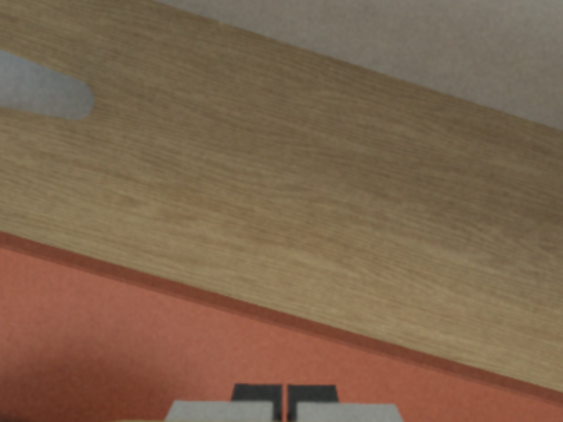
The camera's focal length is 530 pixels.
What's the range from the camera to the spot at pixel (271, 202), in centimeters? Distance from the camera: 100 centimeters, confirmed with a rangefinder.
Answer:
It's 100 centimeters, as stated.
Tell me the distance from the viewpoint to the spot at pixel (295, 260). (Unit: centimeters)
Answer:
The camera is 101.1 centimeters from the spot at pixel (295, 260).
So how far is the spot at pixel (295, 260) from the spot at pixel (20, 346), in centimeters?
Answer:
I get 76.6 centimeters.
